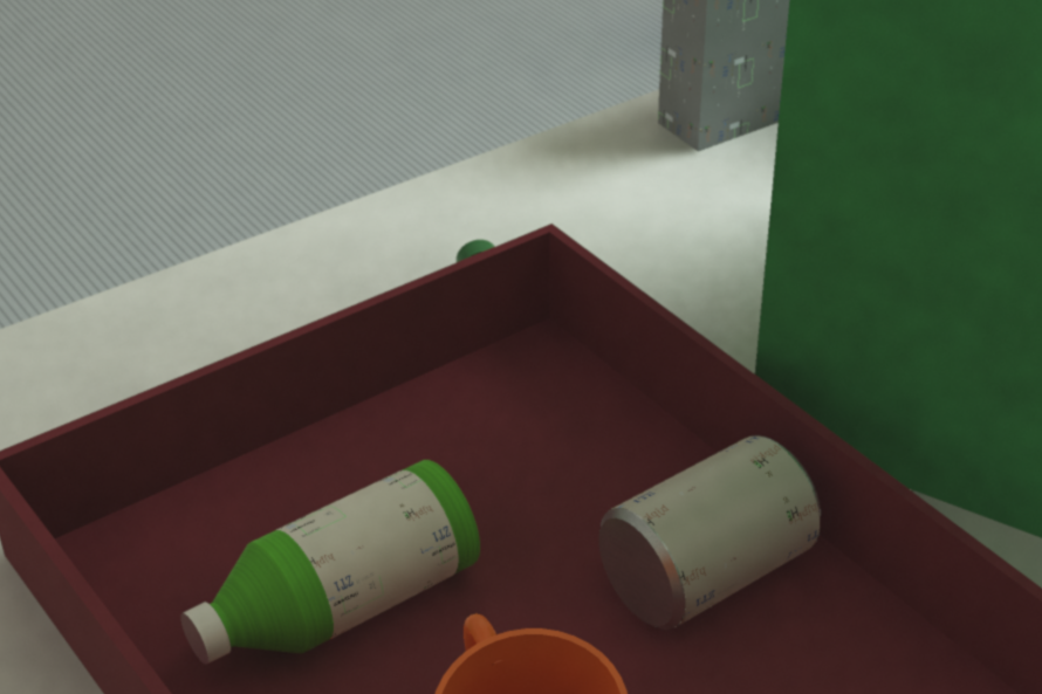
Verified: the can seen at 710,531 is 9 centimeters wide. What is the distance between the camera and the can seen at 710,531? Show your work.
Physical size ≈ 9.0 cm (given)
Opposite edges: (680, 473), (741, 588)
Size in pixels = √((741 - 680)² + (588 - 473)²) = 130 px
Focal length ≈ 1700 px
Distance from the camera = focal length · physical size / size in pixels = 1700 · 9.0 / 130 = 117.7 cm
